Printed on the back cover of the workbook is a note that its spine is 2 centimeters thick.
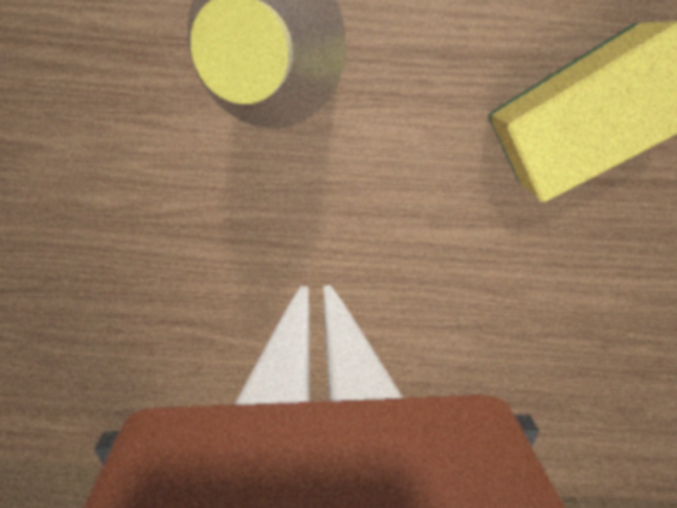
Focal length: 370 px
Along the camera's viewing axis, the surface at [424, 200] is 31 centimeters out.
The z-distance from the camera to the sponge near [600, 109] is 23.4 centimeters.
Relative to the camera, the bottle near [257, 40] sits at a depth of 10.9 centimeters.
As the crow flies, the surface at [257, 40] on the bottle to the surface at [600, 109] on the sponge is 22.8 centimeters.
